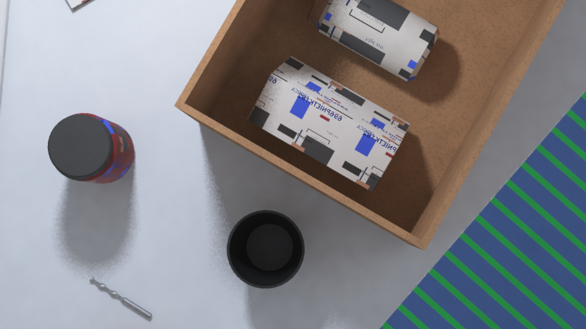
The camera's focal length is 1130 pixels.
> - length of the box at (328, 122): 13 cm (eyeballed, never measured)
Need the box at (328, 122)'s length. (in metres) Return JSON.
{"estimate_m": 0.17}
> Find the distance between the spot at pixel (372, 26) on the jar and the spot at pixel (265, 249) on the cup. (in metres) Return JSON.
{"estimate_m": 0.3}
